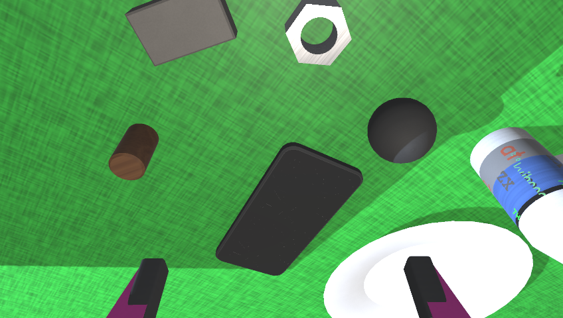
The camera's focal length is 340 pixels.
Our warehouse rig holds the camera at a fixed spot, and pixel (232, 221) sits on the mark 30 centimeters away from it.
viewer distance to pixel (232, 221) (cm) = 30
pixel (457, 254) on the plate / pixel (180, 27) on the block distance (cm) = 31
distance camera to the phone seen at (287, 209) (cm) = 28
